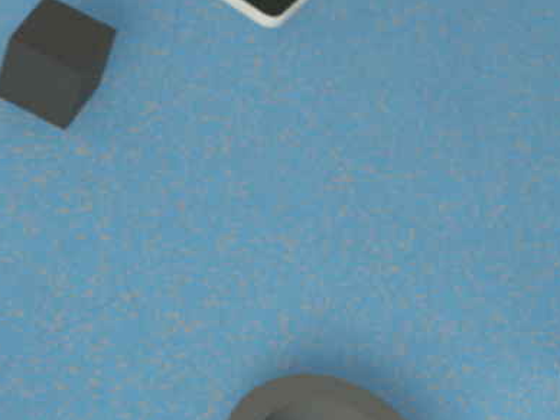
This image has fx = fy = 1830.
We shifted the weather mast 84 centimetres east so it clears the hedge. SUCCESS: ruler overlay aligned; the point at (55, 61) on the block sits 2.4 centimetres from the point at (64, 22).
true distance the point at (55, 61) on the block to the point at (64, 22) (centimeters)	2.4
